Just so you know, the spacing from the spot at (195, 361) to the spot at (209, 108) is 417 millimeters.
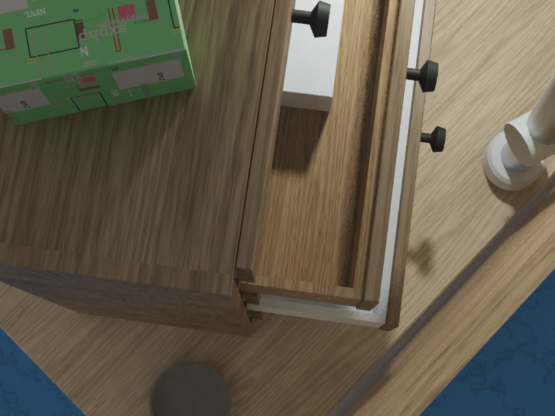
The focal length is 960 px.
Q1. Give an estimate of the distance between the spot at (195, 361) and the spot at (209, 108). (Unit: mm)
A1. 417

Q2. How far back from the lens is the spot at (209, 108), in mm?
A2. 562

